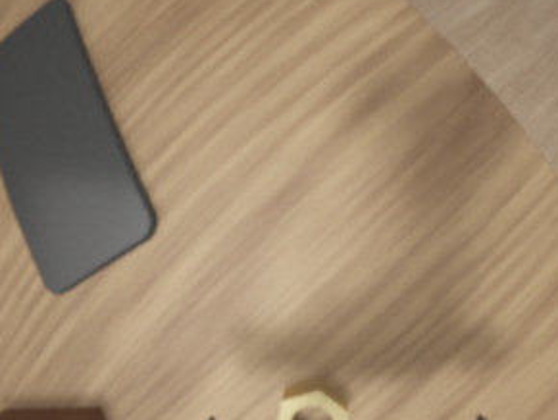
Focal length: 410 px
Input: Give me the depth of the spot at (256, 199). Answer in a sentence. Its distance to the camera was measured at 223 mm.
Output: The distance between the lens and the spot at (256, 199) is 223 mm.
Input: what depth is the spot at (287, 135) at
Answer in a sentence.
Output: The distance from the camera to the spot at (287, 135) is 222 mm.
